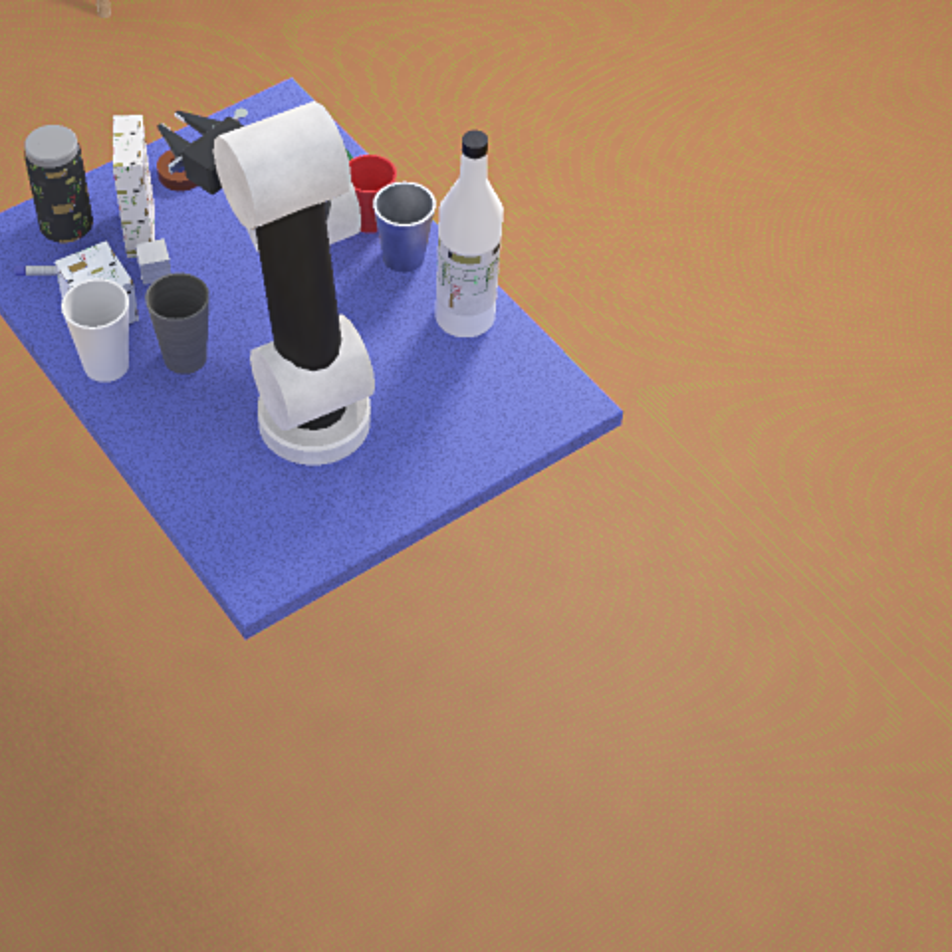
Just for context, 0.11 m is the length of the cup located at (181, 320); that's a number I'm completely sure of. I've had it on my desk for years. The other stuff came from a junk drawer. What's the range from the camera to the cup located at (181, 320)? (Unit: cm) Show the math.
True size = 11.0 cm (as stated)
Opposite edges: (177, 274), (177, 371)
Size in the image = 371 - 274 = 97 px
Focal length ≈ 1820 px
Depth = focal length · true size / size in the image = 1820 · 11.0 / 97 = 206.4 cm
